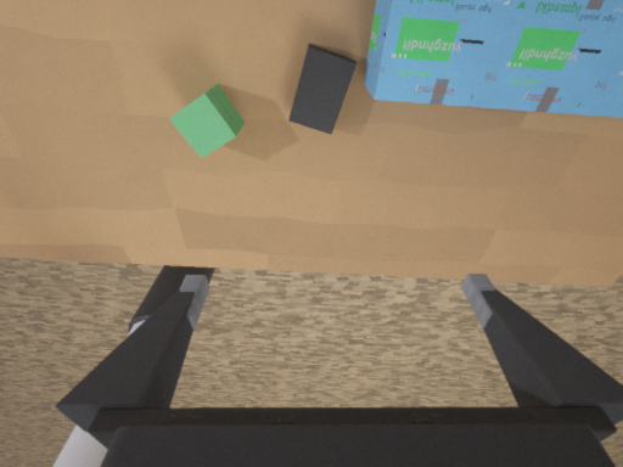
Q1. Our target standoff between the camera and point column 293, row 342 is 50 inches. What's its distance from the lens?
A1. It's 64.3 inches away.

